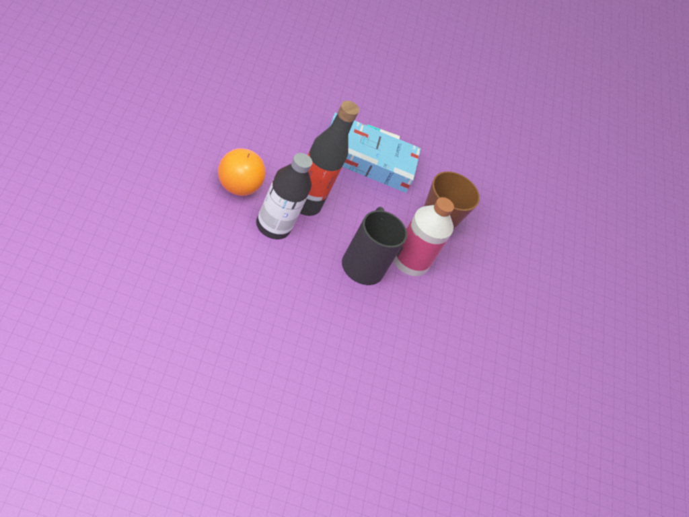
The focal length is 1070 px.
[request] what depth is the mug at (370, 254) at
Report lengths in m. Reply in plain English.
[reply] 1.72 m or so.
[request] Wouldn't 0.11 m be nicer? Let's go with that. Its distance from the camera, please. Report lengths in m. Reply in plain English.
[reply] The depth is 1.72 m.
